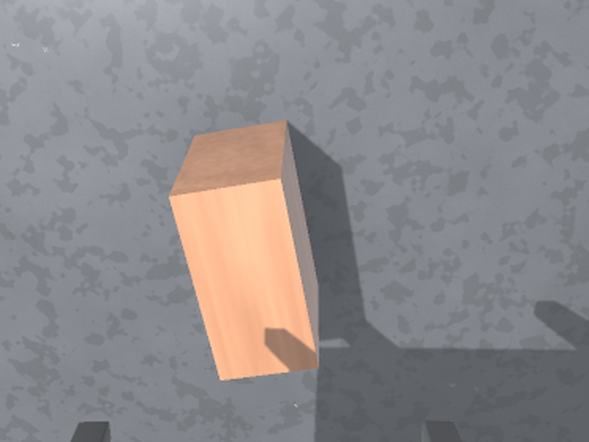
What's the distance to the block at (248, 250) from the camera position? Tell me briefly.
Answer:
Looks like 249 mm.
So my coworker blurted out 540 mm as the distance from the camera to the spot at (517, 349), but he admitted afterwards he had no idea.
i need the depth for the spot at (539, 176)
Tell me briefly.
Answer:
Estimated at 299 mm.
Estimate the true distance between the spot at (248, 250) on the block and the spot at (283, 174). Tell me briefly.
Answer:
It comes to 28 mm.
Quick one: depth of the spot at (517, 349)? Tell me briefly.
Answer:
Roughly 337 mm.
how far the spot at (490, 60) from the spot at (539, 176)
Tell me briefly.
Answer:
About 53 mm, straight-line.
